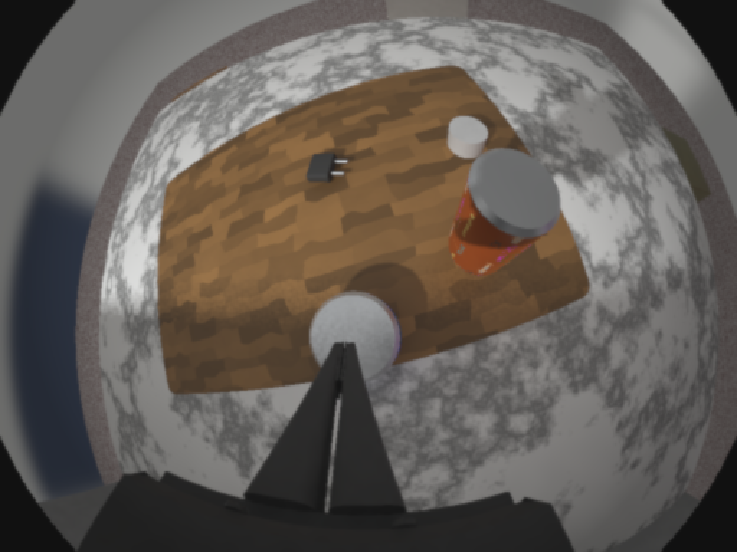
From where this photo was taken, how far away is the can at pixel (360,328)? 21.6 centimeters.
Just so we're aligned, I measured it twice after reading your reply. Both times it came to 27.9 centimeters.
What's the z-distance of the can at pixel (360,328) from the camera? 27.9 centimeters.
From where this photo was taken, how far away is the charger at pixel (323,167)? 36.3 centimeters.
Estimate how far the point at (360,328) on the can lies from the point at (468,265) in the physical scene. 14.7 centimeters.
